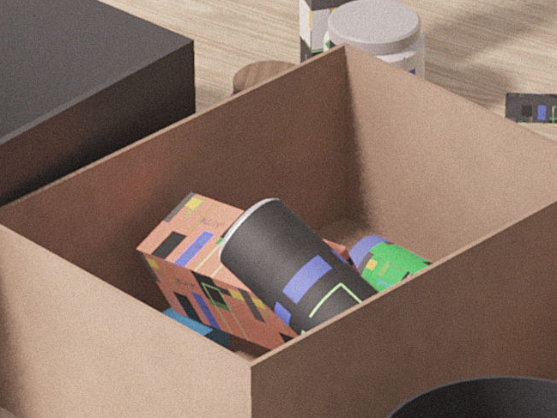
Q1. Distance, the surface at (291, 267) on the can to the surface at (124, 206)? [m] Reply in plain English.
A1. Around 0.24 m, point to point.

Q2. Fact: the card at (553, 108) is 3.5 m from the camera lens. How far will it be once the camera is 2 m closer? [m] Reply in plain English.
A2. That comes to 1.5 m.

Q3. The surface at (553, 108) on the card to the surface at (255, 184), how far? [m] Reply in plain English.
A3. Straight line: 0.38 m.

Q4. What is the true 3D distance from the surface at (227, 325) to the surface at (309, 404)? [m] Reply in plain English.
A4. I get 0.22 m.

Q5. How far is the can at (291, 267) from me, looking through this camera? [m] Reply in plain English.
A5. The camera is 2.93 m from the can at (291, 267).

